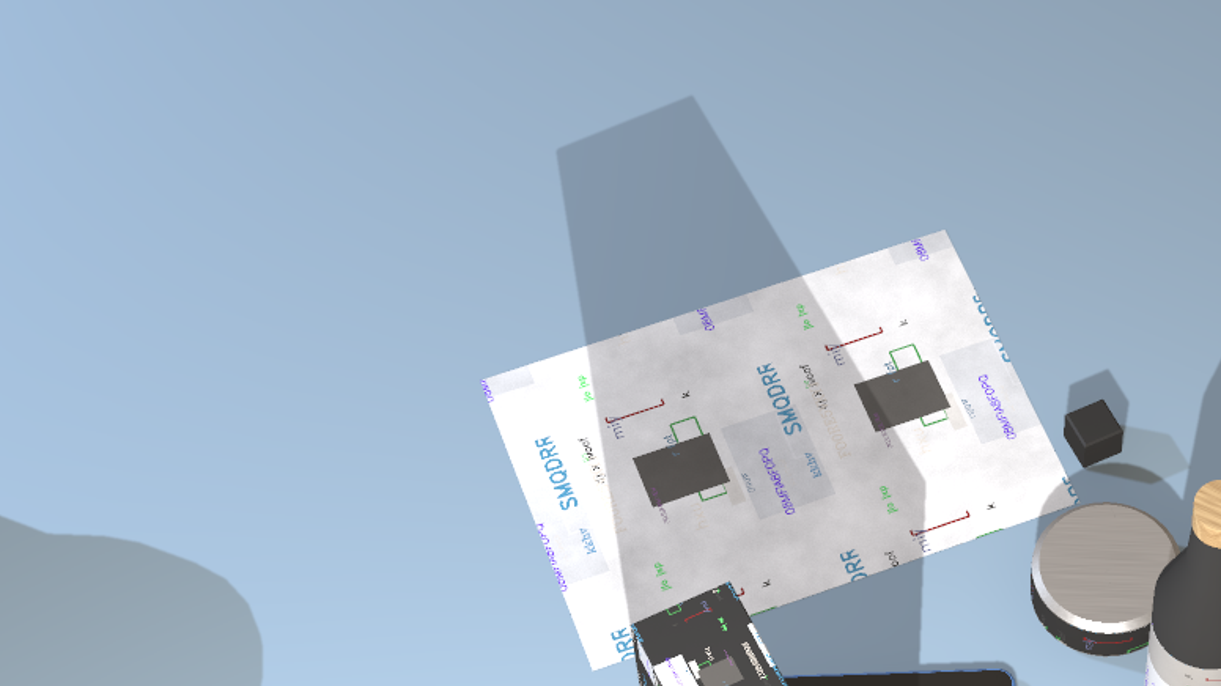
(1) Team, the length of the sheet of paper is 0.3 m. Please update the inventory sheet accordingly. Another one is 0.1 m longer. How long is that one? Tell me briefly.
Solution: That comes to 0.4 m.
